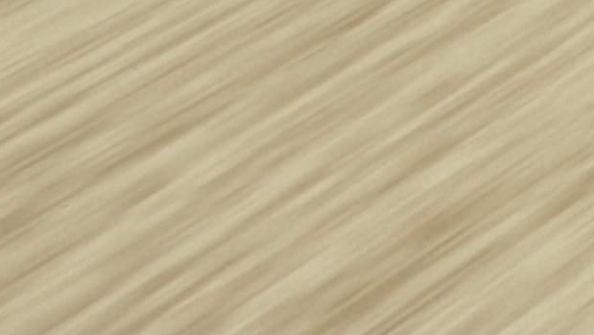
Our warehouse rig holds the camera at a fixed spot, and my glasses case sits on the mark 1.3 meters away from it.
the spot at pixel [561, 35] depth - 0.875 meters
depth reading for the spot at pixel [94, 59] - 0.806 meters
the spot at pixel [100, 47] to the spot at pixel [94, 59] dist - 0.005 meters
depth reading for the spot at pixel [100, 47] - 0.81 meters
